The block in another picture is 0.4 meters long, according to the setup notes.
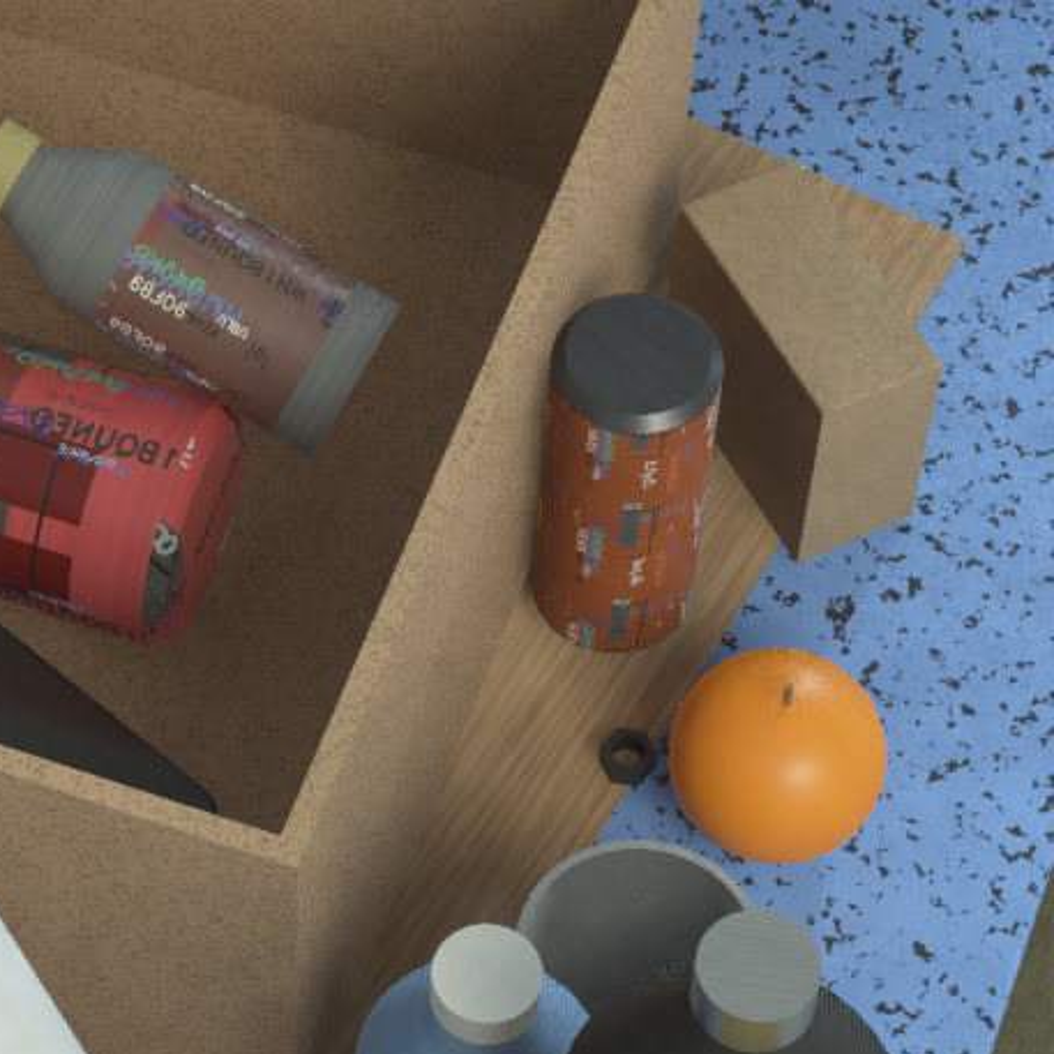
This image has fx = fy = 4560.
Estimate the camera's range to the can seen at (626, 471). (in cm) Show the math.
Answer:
True size ≈ 5.2 cm
Edges: (543, 461), (707, 484)
Size in the image = sqrt((707 - 543)^2 + (484 - 461)^2) = 166 px
Distance from the camera = focal length * true size / size in the image = 4560 * 5.2 / 166 = 142.8 cm
